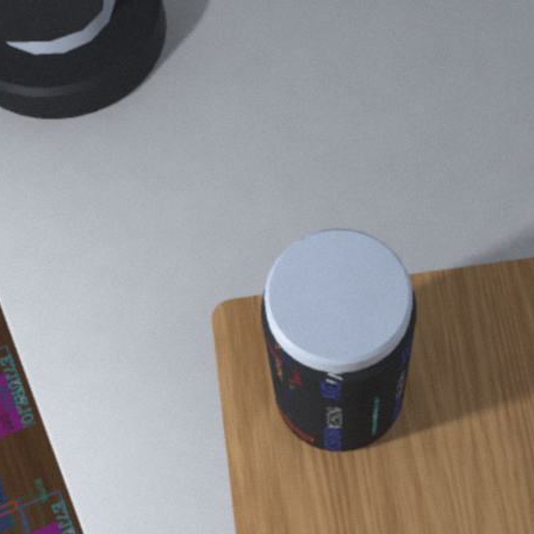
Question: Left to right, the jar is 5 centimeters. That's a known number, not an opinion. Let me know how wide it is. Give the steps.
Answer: Physical span = 5.0 cm (as stated)
No estimate is needed, so the answer is 5.0 cm.
